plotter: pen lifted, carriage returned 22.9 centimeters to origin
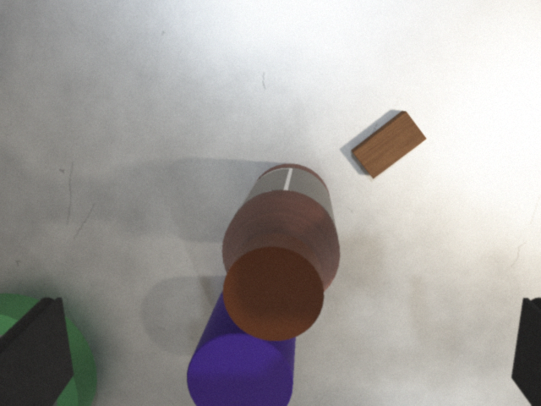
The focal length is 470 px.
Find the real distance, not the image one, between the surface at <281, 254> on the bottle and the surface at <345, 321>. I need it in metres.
About 0.147 m.
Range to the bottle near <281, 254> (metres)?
About 0.134 m.
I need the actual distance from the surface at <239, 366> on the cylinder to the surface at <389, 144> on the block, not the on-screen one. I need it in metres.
About 0.126 m.
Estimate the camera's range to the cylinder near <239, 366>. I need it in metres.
About 0.202 m.
